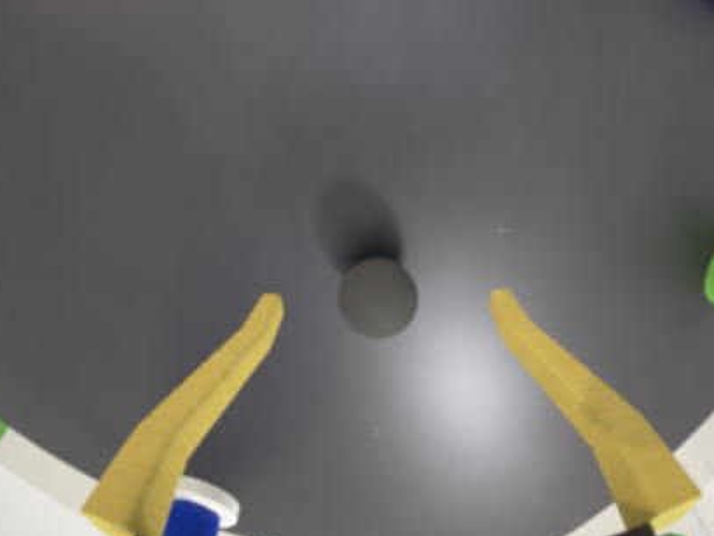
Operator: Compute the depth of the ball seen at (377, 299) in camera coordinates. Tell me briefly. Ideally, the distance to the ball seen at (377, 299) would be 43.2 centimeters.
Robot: Maybe 16.8 centimeters.
